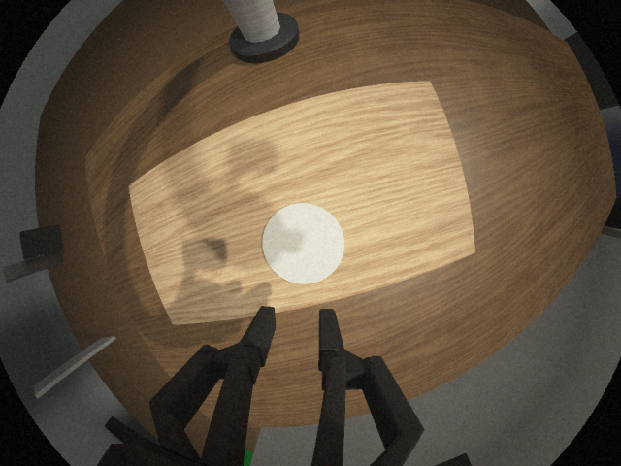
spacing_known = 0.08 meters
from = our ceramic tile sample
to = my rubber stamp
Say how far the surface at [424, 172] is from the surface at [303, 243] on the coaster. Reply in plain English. 0.16 meters
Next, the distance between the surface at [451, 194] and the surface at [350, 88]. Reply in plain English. About 0.17 meters.
